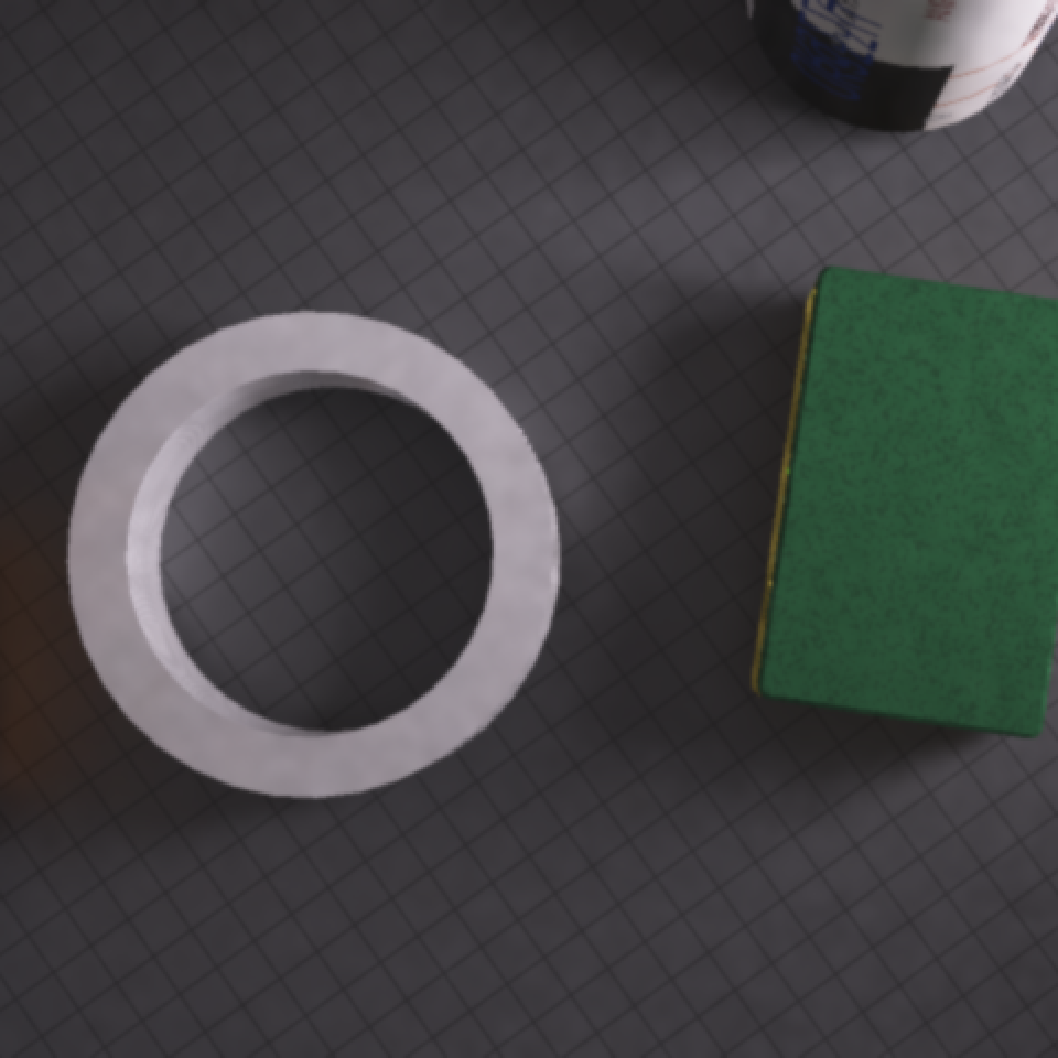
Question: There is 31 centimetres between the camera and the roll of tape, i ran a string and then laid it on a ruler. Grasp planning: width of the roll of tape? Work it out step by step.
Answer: Distance = 31.0 cm (as stated)
Edges: (93, 663), (528, 445)
Size in pixels = √((528 - 93)² + (663 - 445)²) = 487 px
Focal length ≈ 1830 px
Real size = distance · size in pixels / focal length = 31.0 · 487 / 1830 = 8.2 cm
